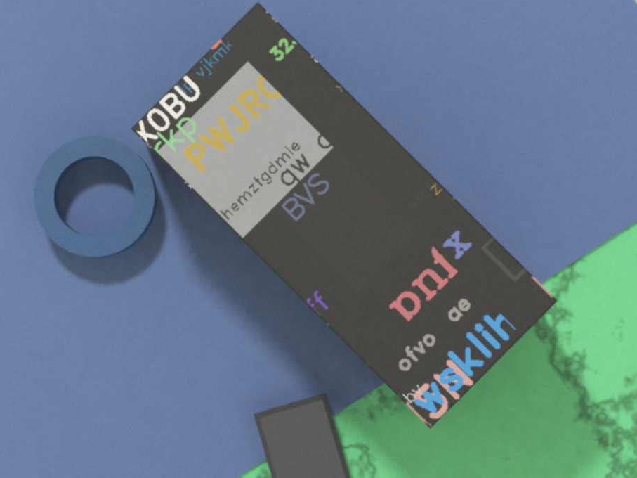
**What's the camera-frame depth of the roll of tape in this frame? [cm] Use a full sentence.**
In camera coordinates, the roll of tape has a depth of 107.9 centimetres.

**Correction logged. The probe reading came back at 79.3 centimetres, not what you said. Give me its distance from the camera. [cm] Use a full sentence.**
The scene depth at the roll of tape is 79.3 centimetres.

